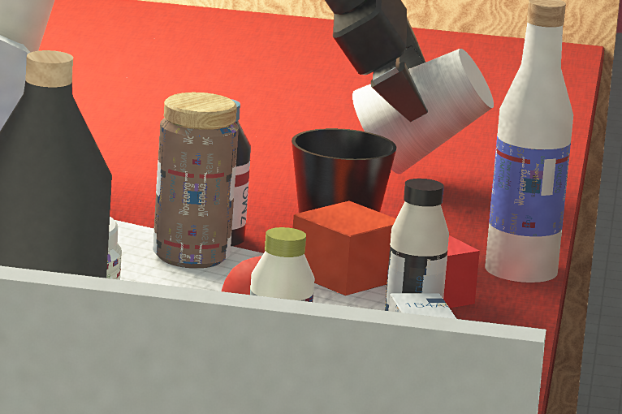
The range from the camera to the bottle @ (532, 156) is 248 centimeters.
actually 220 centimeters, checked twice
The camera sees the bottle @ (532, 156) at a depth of 220 centimeters.
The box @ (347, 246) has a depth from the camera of 217 centimeters.
